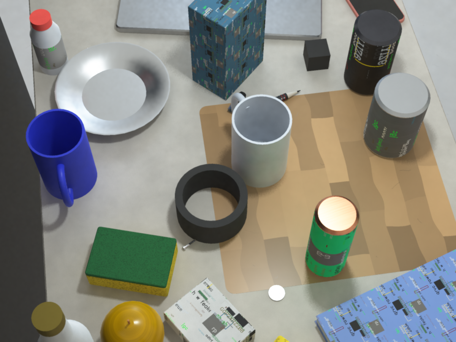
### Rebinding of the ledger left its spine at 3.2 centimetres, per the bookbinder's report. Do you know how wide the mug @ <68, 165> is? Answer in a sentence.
It measures about 7.3 centimetres.

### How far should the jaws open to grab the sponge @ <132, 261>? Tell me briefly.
The sponge @ <132, 261>: about 7.5 centimetres.

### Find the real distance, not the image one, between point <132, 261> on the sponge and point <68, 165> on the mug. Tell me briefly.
14.8 centimetres

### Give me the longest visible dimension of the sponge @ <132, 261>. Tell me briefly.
10.8 centimetres end to end.

